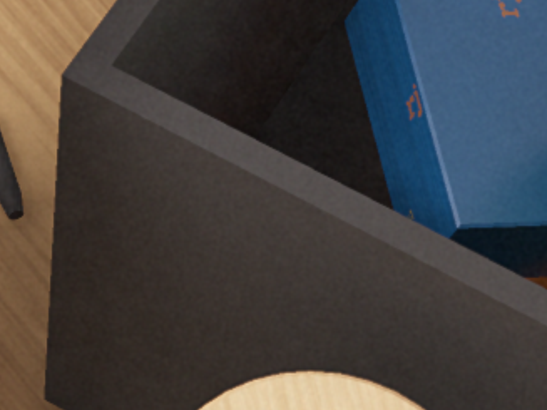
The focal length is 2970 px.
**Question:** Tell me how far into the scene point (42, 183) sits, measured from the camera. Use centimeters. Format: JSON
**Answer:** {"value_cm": 91.2}

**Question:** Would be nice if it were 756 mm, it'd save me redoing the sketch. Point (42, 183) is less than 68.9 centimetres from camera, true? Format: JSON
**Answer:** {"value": false}

